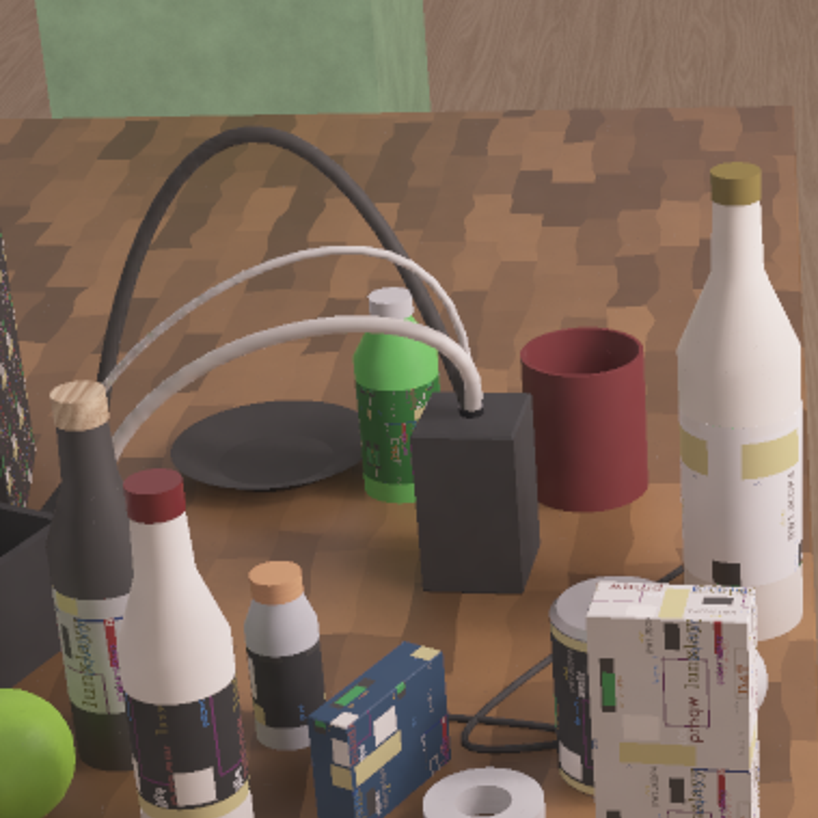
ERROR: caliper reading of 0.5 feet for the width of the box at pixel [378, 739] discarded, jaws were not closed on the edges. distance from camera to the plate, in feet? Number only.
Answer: 6.1
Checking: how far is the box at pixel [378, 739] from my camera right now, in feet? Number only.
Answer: 4.6
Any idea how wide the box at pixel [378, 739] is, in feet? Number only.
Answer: 0.3
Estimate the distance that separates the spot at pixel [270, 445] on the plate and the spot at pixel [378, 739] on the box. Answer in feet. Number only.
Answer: 1.7
